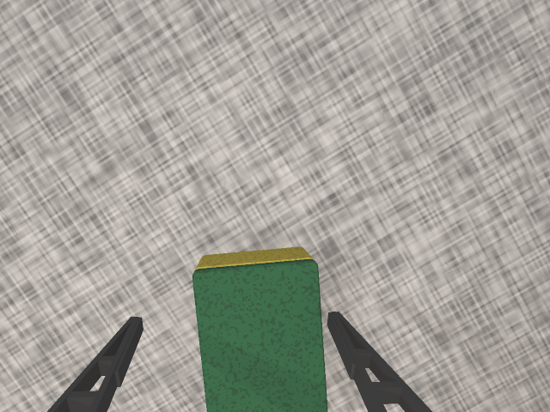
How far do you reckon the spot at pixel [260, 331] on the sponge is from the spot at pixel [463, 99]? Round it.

The spot at pixel [260, 331] on the sponge and the spot at pixel [463, 99] are 8 inches apart.

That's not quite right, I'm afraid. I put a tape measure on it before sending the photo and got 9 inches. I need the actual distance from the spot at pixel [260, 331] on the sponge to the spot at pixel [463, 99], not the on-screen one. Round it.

The direct distance between the spot at pixel [260, 331] on the sponge and the spot at pixel [463, 99] works out to 9 inches.

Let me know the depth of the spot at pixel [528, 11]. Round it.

Seen from the camera, the spot at pixel [528, 11] lies at a depth of 9 inches.

